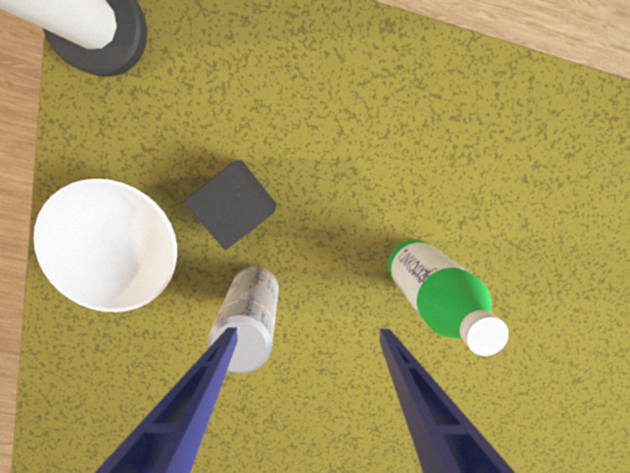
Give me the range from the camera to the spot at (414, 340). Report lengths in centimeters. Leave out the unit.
45.6
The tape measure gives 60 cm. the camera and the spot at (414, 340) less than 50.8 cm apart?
No.
